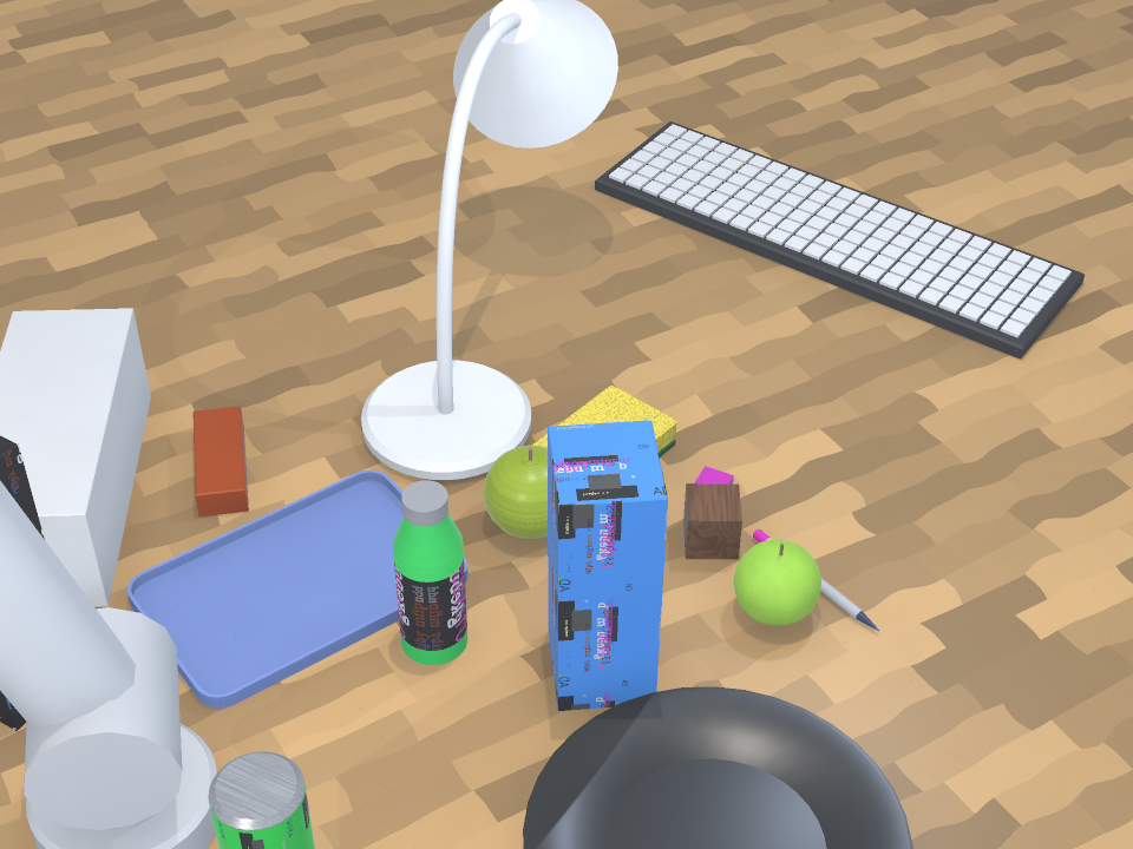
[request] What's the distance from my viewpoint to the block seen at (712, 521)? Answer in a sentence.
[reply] The range from the camera to the block seen at (712, 521) is 1.25 m.
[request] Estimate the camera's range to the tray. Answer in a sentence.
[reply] The camera sees the tray at a depth of 1.25 m.
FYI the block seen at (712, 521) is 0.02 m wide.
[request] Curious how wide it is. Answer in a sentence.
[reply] The physical width of the block seen at (712, 521) comes out to 0.02 m.
